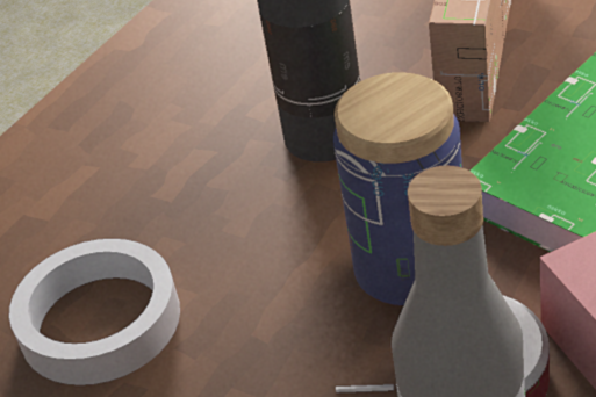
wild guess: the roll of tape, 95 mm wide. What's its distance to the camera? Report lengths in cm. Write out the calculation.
Physical size ≈ 9.6 cm
Edge pixels: (16, 338), (174, 285)
Size in pixels = √((174 - 16)² + (338 - 285)²) = 167 px
Focal length ≈ 1260 px
Distance from the camera = focal length × physical size / size in pixels = 1260 × 9.6 / 167 = 72.4 cm
